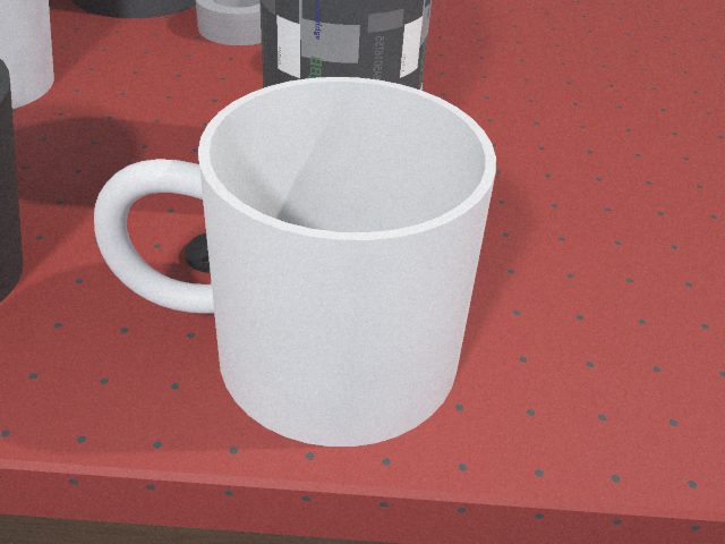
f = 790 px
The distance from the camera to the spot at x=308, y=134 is 265 millimetres.
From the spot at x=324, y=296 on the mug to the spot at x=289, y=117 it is 78 millimetres.
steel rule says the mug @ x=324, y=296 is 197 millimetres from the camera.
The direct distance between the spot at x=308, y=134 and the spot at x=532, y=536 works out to 143 millimetres.
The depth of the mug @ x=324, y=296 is 197 millimetres.
